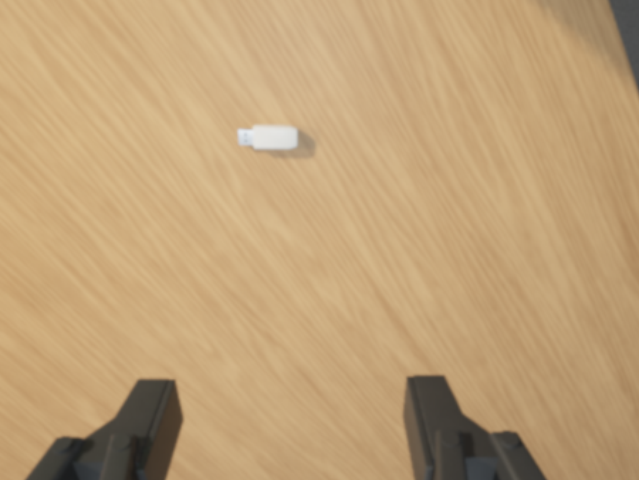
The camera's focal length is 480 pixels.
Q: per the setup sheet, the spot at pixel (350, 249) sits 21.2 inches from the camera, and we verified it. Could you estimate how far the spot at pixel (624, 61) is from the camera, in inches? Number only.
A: 17.6
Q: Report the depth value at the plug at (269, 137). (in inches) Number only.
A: 18.3
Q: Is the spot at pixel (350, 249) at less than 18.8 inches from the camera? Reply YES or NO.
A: NO
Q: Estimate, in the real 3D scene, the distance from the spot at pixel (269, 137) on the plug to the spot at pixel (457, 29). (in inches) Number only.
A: 7.9
